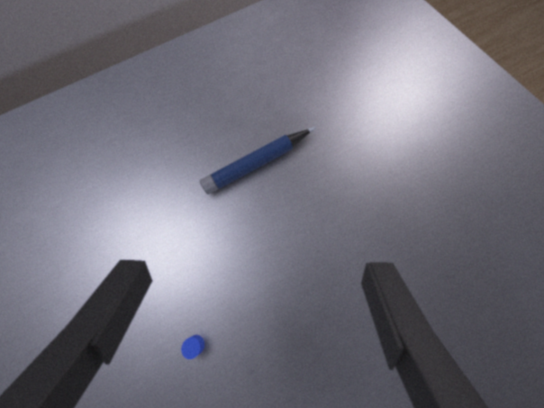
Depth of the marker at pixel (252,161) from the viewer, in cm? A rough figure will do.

roughly 26 centimeters

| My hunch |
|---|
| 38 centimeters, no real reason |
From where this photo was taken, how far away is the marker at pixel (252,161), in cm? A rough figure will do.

roughly 26 centimeters

